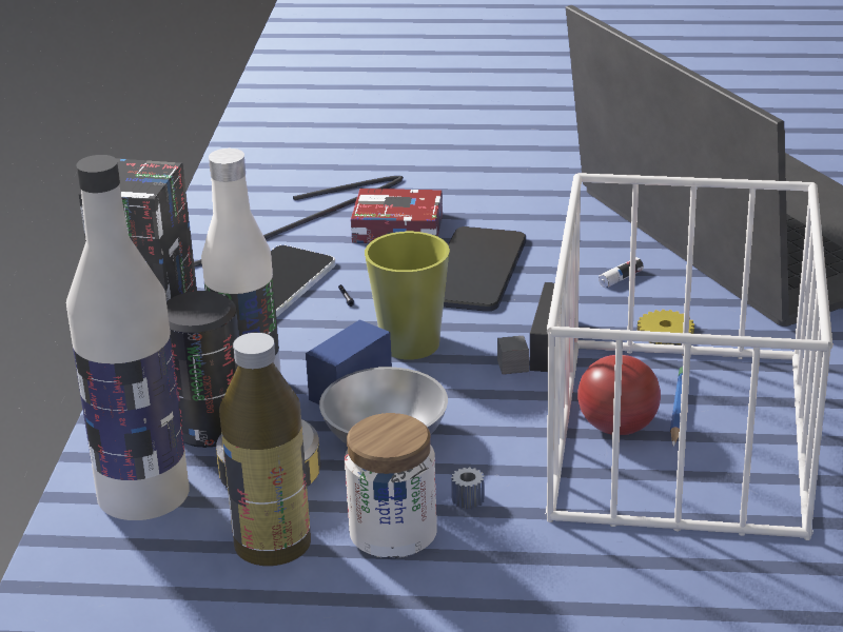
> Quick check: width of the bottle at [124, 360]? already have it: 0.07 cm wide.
I think there's been a mix-up: it looks like 0.07 meters, not 0.07 cm.
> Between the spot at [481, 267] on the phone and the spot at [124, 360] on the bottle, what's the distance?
0.5 meters.
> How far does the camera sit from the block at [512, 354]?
1.55 meters.
